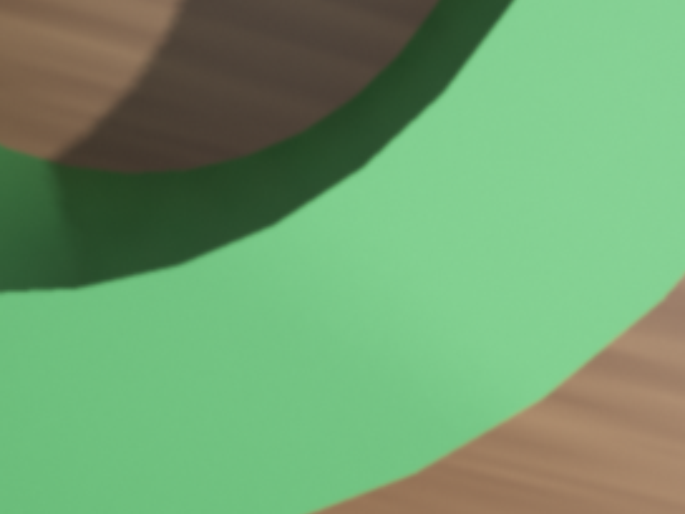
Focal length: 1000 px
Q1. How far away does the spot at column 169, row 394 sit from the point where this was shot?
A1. 6.5 cm

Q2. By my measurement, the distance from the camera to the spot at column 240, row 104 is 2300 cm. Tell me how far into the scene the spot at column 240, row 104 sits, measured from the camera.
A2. I think there's been a mix-up: it looks like 10.9 cm, not 2300 cm.

